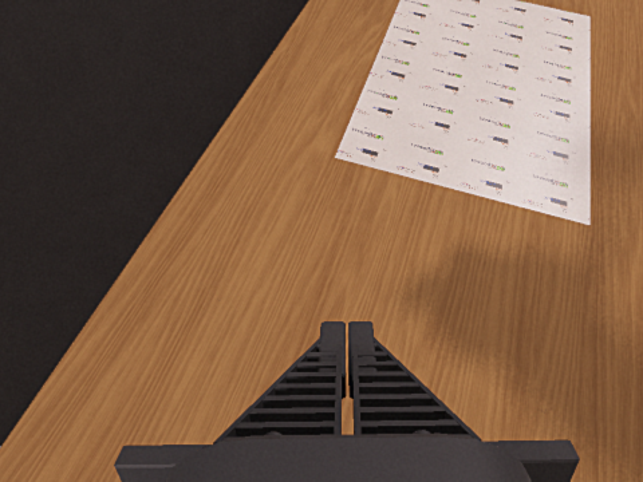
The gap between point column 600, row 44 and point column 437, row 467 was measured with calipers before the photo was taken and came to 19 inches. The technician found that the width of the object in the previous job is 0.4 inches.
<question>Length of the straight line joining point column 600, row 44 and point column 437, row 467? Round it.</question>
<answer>19 inches</answer>
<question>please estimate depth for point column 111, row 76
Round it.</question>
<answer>24 inches</answer>
